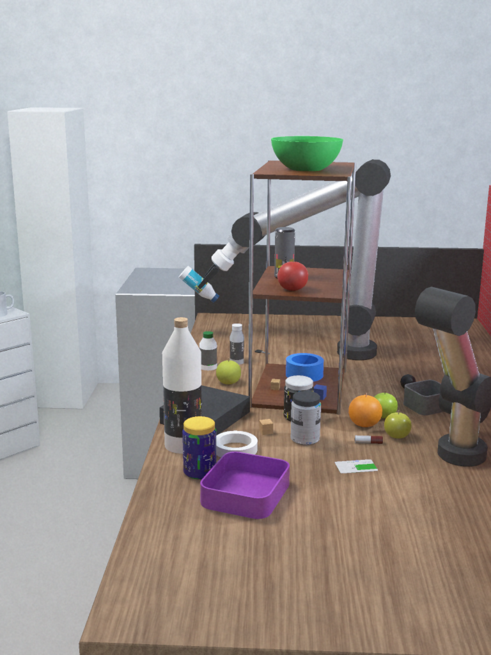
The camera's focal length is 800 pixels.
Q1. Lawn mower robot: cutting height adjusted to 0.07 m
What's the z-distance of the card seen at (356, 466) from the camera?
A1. 1.79 m

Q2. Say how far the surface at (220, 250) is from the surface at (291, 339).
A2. 0.38 m

